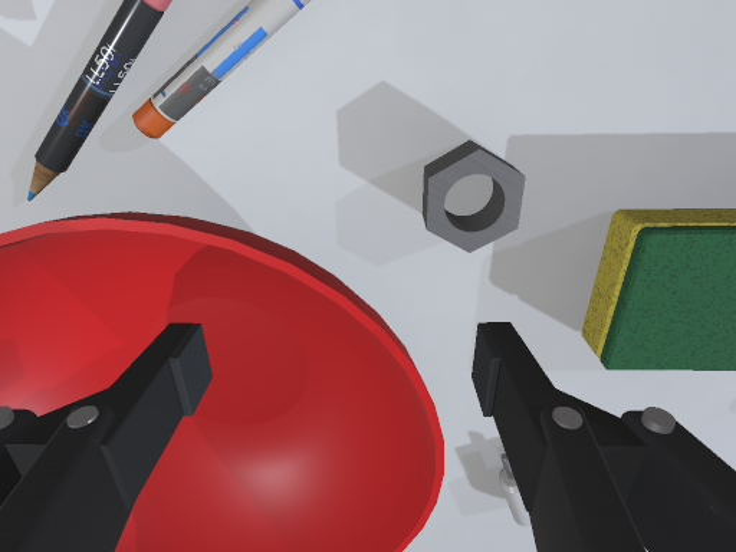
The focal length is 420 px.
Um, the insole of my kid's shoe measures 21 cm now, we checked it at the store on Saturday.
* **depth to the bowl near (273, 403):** 21 cm
